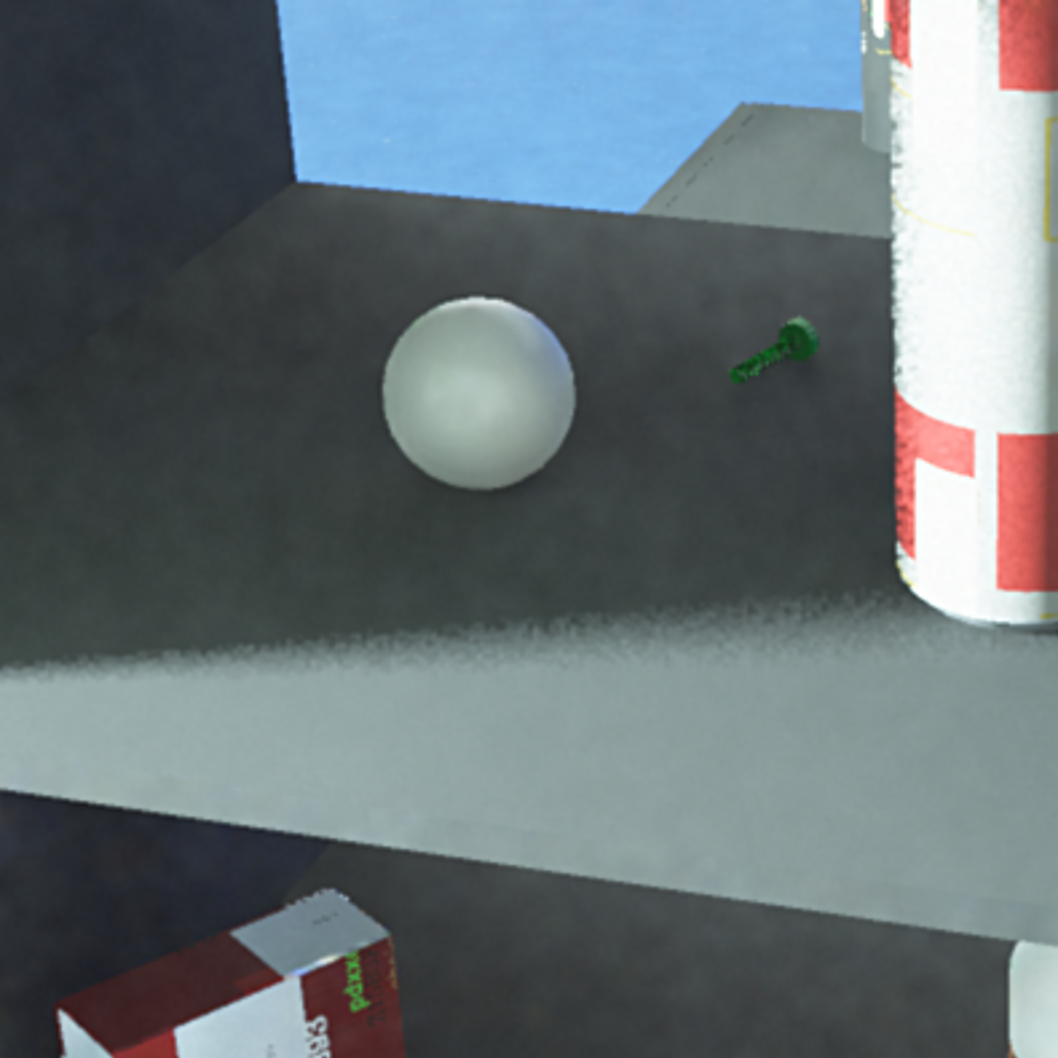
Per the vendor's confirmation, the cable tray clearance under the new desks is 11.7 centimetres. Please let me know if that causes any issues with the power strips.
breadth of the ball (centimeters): 3.8
